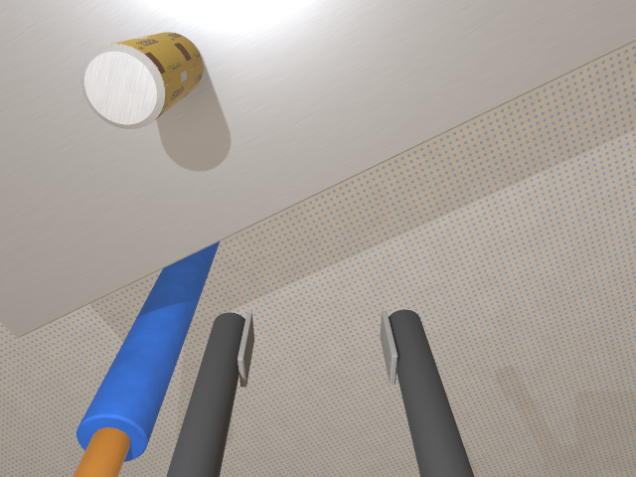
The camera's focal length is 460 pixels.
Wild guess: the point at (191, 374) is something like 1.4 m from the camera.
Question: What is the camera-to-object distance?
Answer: Approx. 1.521 m

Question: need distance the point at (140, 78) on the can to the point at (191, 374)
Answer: Approx. 1.379 m

